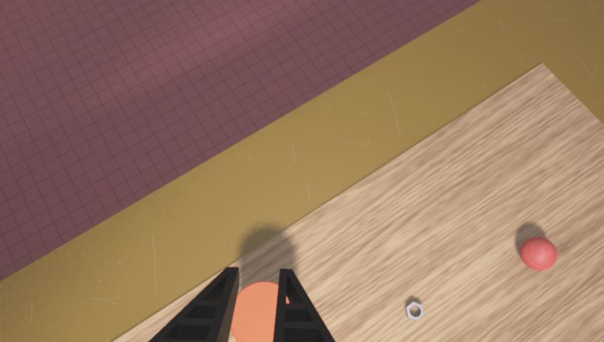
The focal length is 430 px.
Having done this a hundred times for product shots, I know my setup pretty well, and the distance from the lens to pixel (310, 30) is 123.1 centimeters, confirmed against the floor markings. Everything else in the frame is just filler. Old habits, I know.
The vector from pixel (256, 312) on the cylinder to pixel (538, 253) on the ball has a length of 21.3 centimeters.
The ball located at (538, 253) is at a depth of 31.9 centimeters.
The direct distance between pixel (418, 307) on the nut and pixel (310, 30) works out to 103.9 centimeters.
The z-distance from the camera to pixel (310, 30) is 123.1 centimeters.
